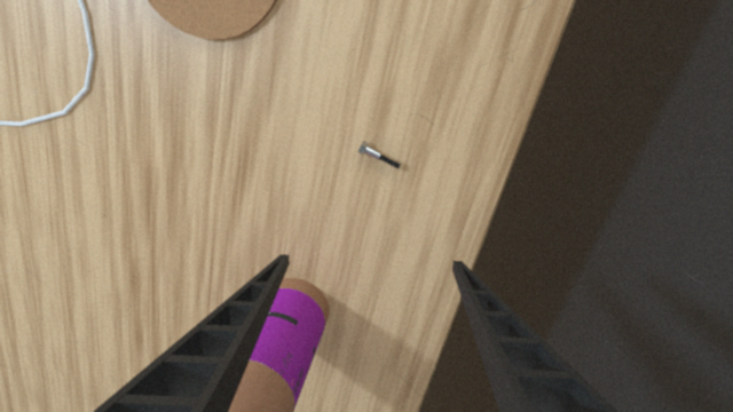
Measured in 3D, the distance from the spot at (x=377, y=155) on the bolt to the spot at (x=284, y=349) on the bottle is 13.4 cm.
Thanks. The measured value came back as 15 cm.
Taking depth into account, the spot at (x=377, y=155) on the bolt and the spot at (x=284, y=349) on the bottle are 15 cm apart.
